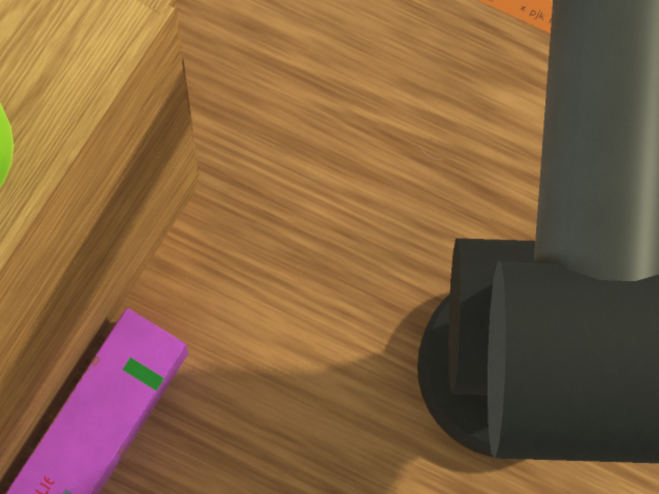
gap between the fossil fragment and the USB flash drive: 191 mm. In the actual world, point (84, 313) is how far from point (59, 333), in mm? 42
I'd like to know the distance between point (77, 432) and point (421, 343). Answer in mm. 228
